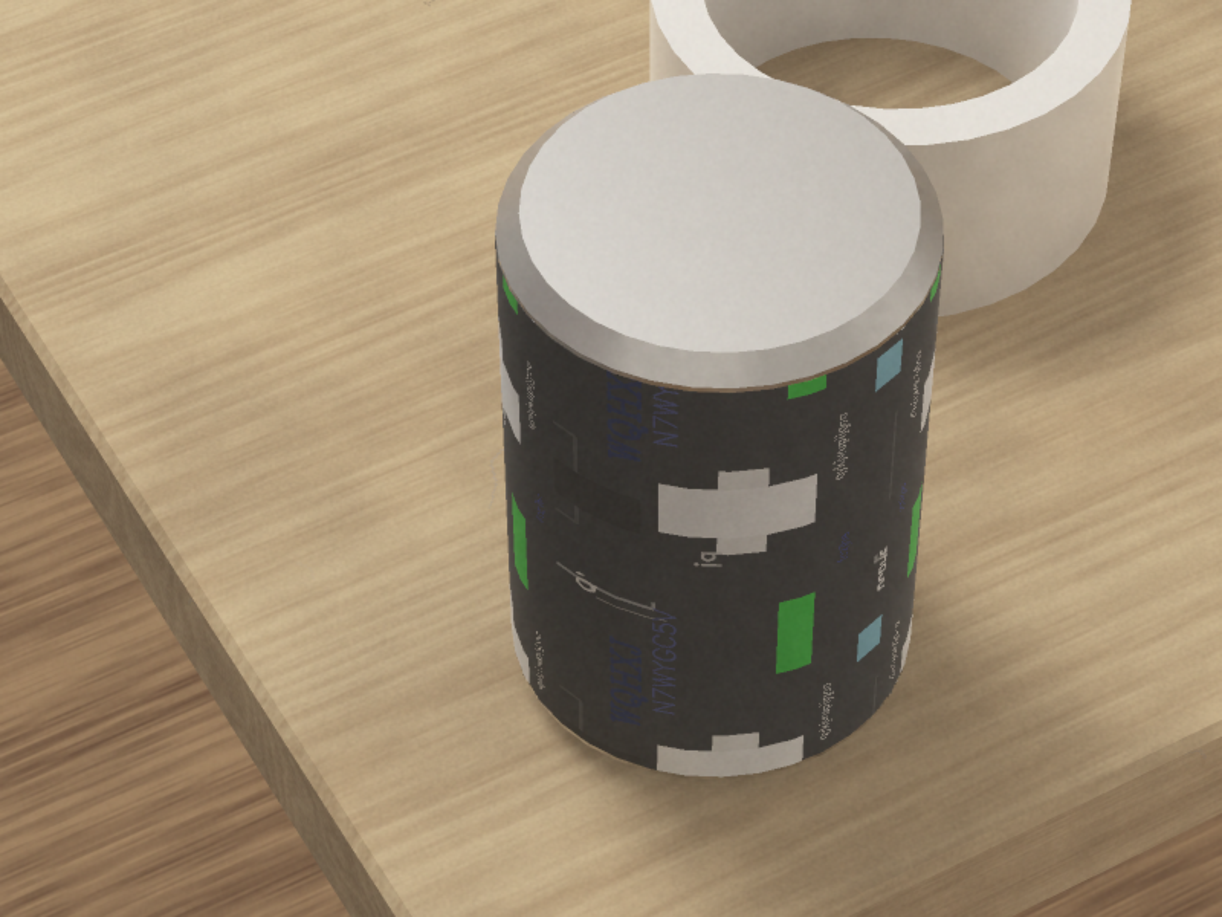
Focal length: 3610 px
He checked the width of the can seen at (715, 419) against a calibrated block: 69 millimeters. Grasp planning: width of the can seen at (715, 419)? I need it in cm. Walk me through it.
Real size = 6.9 cm (given)
So the width is 6.9 cm.
